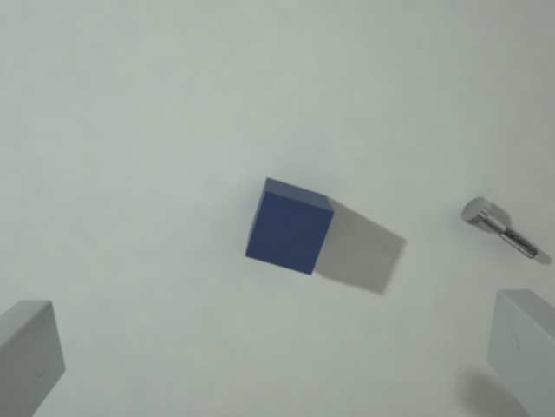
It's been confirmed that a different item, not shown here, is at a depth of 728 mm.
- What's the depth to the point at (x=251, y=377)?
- 229 mm.
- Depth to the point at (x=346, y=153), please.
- 196 mm.
